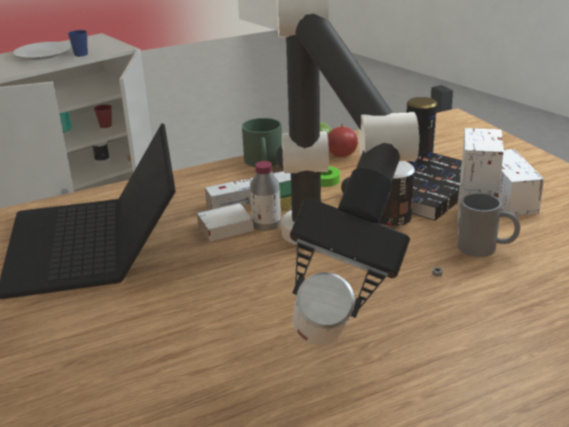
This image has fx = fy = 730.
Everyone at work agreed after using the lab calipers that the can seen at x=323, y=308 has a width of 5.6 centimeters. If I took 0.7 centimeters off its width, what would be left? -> 4.9 centimeters
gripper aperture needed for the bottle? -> 4.1 centimeters
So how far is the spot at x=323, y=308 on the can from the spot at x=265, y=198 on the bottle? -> 36.1 centimeters
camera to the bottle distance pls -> 105.7 centimeters
